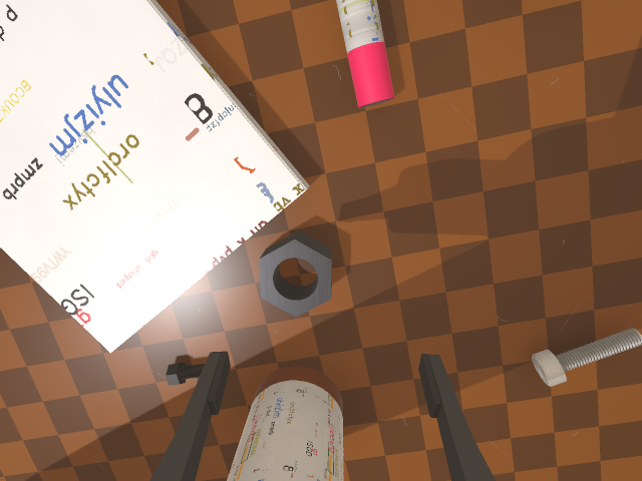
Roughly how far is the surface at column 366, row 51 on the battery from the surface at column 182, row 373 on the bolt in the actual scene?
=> 20.9cm.
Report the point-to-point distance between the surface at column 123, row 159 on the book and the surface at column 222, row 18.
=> 8.7cm.
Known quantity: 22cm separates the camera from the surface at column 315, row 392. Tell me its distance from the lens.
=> 22cm.
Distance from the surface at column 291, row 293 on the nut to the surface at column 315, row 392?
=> 6cm.
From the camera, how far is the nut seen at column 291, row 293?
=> 21.5cm.
